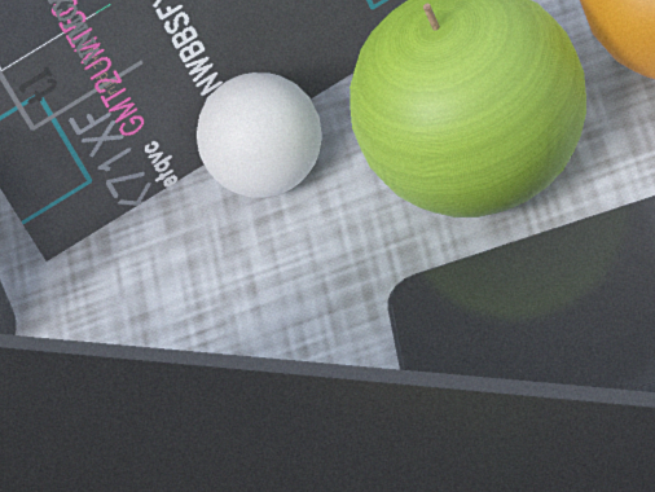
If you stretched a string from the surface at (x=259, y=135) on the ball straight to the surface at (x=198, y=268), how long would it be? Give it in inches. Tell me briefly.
I'd say 2.1 in.
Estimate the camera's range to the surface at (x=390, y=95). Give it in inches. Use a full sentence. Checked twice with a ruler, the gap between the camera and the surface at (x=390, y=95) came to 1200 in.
It looks closer to 38.5 in, so I'd double-check that 1200 in.
